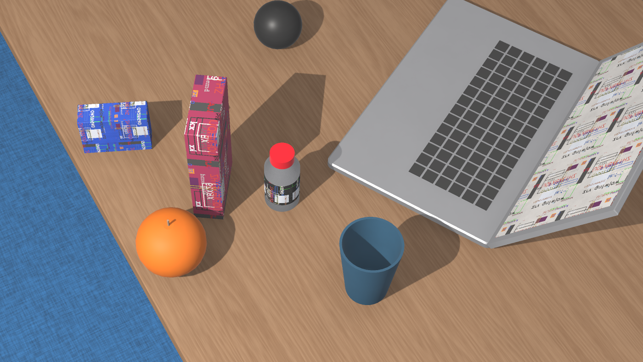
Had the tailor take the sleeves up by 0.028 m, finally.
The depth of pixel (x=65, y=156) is 2.5 m.
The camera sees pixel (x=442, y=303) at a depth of 1.3 m.
